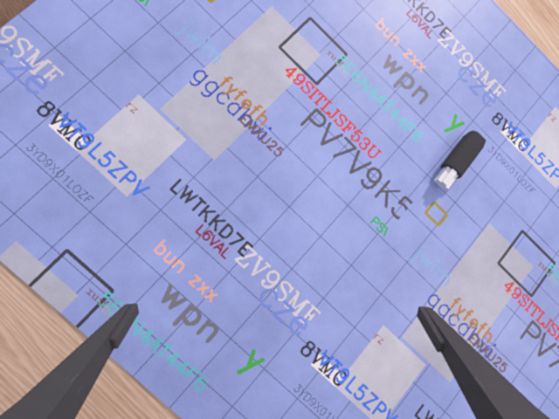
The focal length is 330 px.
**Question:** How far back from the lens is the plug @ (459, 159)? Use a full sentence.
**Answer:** The distance from the camera to the plug @ (459, 159) is 27.5 cm.

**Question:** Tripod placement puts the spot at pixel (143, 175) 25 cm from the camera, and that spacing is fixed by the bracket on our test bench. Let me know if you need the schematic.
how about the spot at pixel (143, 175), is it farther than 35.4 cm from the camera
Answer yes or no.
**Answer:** no

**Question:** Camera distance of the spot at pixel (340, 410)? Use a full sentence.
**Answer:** The distance from the camera to the spot at pixel (340, 410) is 25.9 cm.

